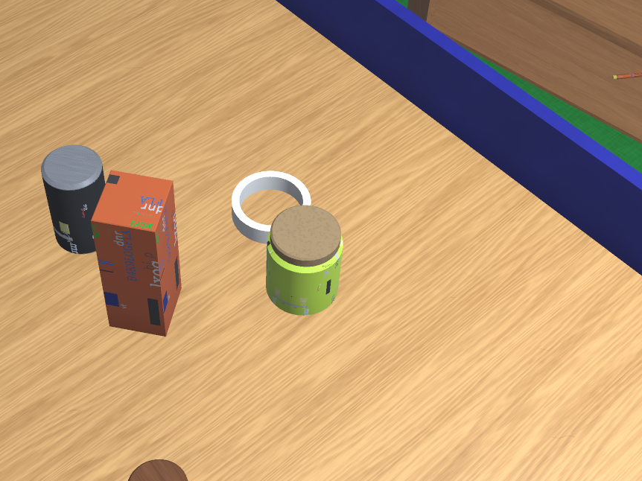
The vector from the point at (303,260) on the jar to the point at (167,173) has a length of 0.285m.
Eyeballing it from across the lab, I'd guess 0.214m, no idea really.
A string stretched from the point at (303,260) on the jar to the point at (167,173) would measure 0.285m.
